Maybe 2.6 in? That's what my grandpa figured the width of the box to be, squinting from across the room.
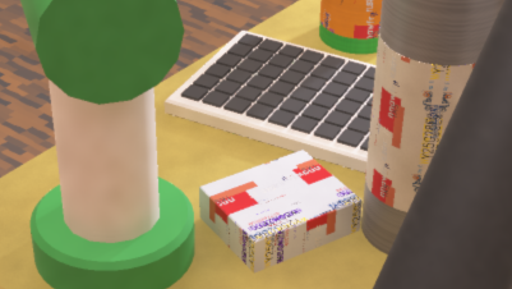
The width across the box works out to 3.6 in.
